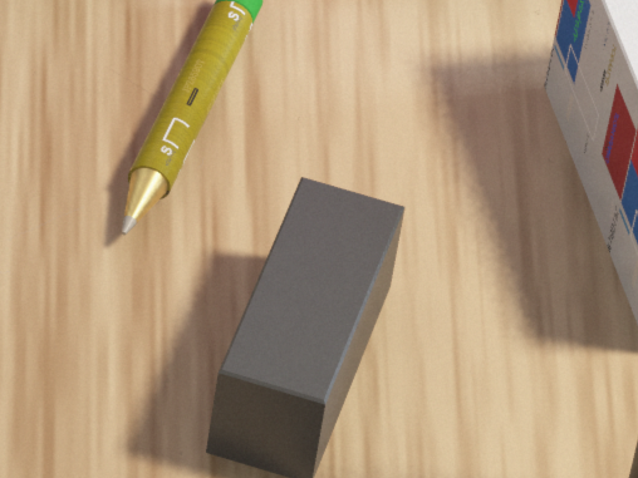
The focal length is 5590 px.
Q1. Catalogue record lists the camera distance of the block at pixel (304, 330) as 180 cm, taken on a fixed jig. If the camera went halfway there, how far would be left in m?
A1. 0.9 meters

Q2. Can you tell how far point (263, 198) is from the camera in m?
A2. 1.9 meters

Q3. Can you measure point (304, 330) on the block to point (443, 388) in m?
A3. 0.07 meters

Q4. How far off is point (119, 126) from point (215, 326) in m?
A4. 0.1 meters

